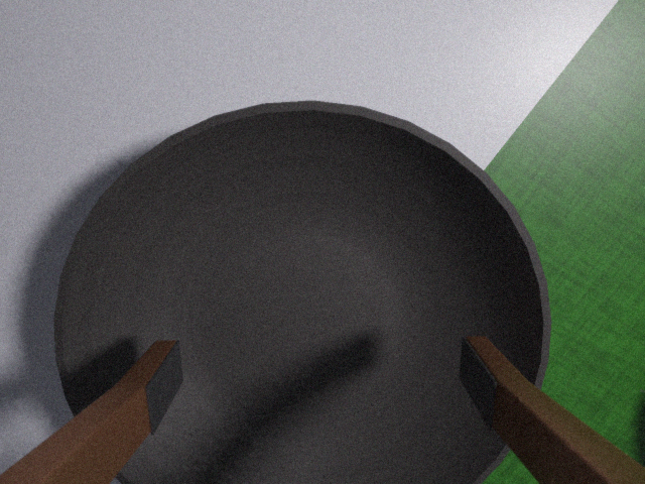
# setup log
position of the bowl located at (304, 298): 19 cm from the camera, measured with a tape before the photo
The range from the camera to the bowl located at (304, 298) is 19 cm.
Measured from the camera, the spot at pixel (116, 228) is 15.4 cm away.
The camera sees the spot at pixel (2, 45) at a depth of 16.5 cm.
